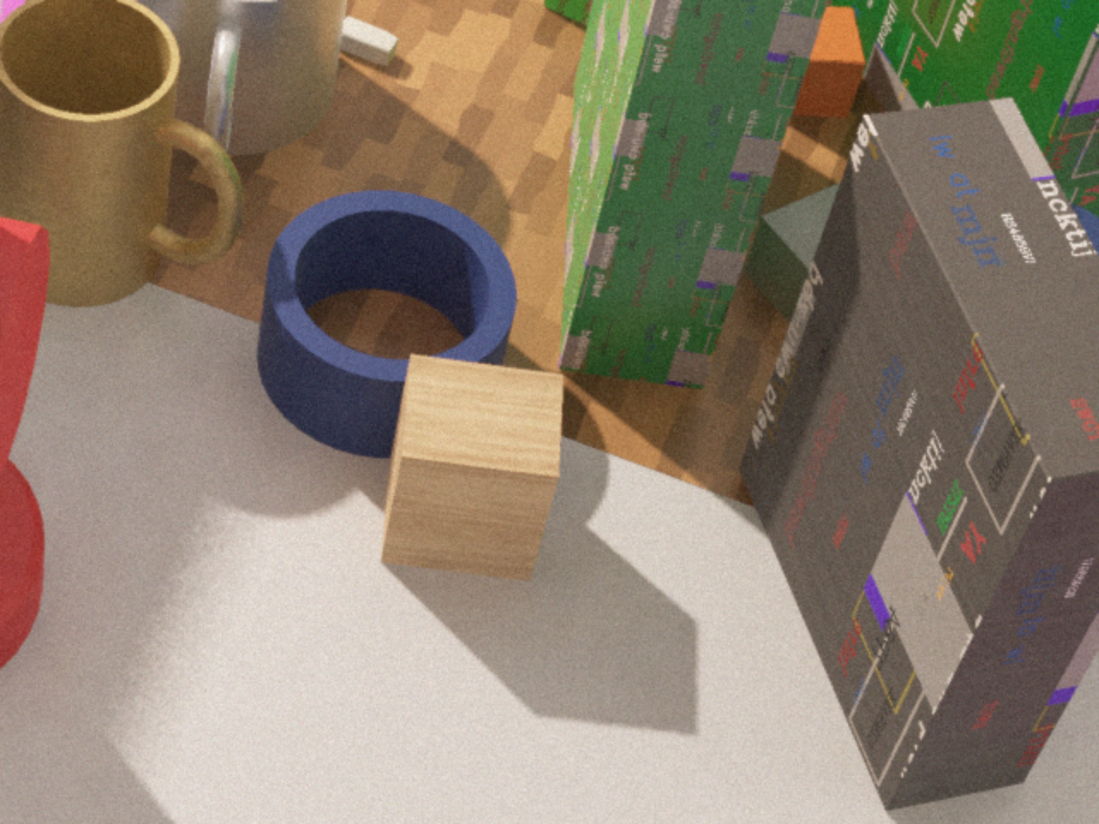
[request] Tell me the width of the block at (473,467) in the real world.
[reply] Approx. 6.1 cm.
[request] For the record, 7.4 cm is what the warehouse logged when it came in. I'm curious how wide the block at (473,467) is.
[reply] 7.4 cm.
